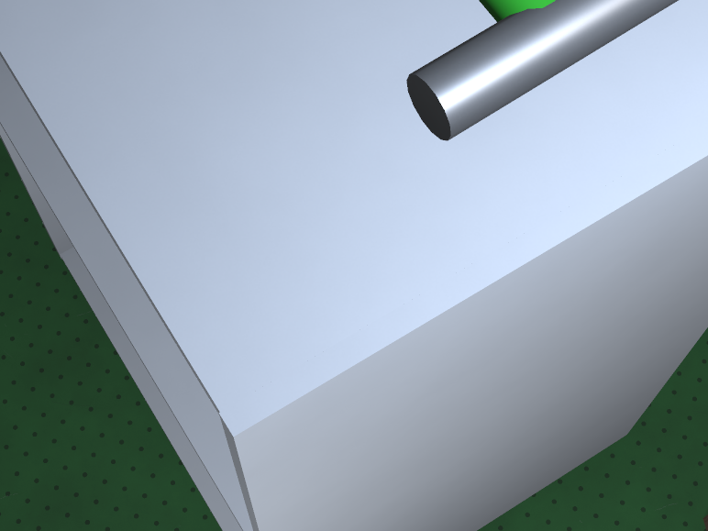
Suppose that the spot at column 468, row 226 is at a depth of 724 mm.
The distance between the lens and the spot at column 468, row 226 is 724 mm.
